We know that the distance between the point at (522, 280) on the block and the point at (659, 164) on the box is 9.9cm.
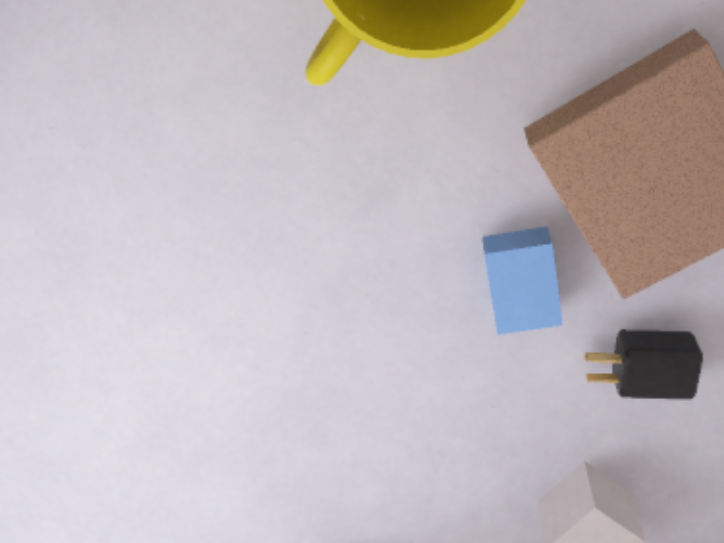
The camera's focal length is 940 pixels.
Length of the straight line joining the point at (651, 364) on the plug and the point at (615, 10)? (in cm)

I get 20.2cm.

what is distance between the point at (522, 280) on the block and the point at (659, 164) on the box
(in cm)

I get 9.9cm.

